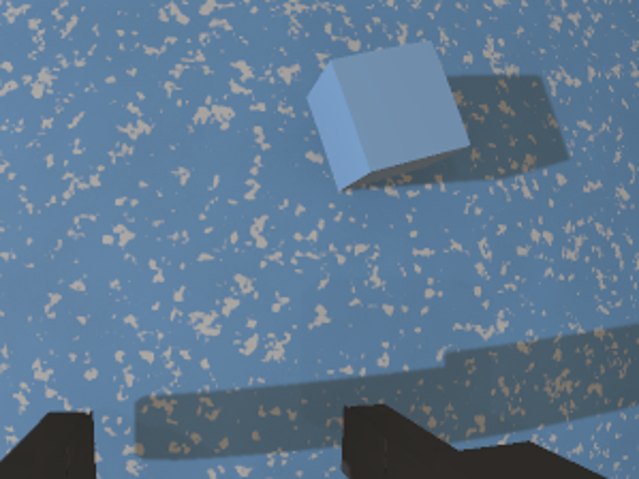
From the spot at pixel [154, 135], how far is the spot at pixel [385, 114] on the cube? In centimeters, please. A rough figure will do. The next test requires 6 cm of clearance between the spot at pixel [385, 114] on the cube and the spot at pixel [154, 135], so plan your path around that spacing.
Around 7 cm.
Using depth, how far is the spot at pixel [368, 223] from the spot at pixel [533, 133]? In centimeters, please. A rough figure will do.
I'd say 8 cm.
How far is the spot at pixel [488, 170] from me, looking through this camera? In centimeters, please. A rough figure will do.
Estimated at 19 cm.
